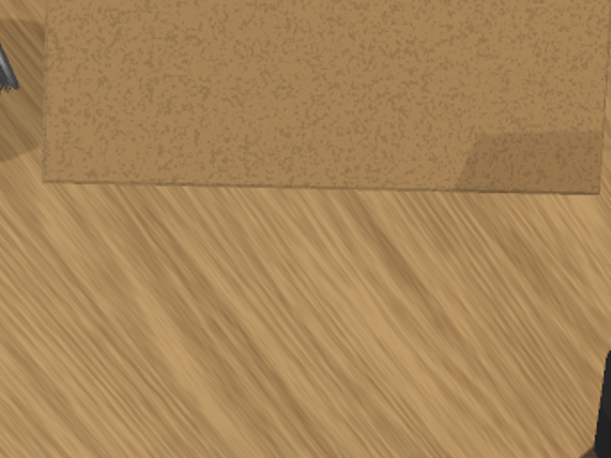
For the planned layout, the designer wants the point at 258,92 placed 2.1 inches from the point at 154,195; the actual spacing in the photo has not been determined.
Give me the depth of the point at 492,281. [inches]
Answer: 11.3 inches
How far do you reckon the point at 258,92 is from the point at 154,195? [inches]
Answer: 2.8 inches
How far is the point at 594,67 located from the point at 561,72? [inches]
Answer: 0.3 inches
